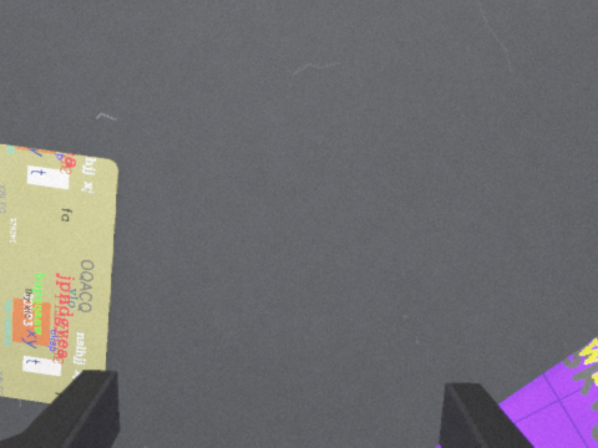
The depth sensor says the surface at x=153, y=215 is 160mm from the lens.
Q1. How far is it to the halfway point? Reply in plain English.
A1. Going by the figure you gave, it's 80mm.

